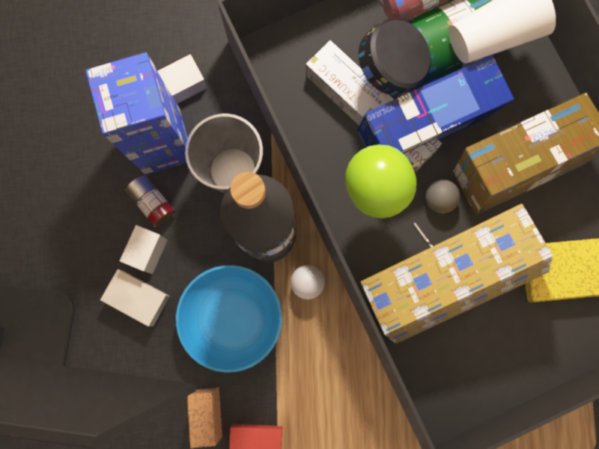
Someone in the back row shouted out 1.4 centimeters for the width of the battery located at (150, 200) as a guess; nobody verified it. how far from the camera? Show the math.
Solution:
Actual size ~ 3.1 cm
Endpoints: (140, 208), (159, 192)
Apparent size = sqrt((159 - 140)**2 + (208 - 192)**2) = 25 px
Focal length ~ 690 px
Distance from the camera = focal length * actual size / apparent size = 690 * 3.1 / 25 = 85.6 cm
